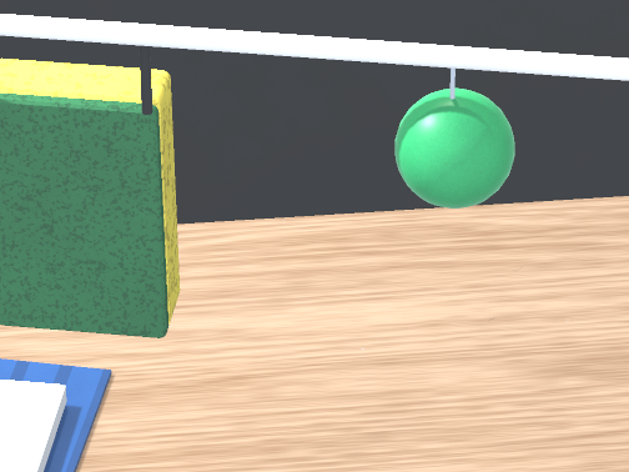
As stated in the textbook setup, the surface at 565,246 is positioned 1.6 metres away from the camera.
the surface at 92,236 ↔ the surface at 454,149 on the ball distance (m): 0.15
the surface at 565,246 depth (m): 1.6
